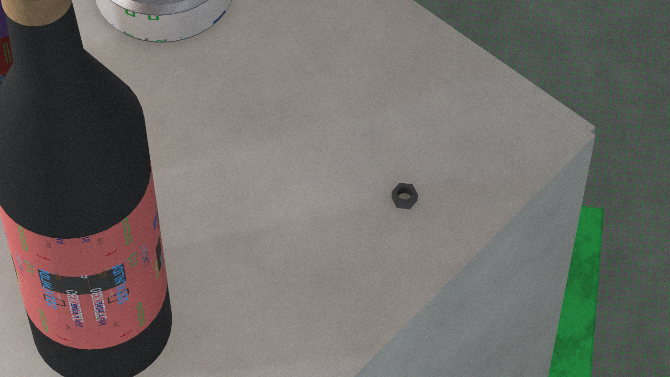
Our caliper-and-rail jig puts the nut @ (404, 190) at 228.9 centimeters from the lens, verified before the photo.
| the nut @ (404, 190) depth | 228.9 centimeters |
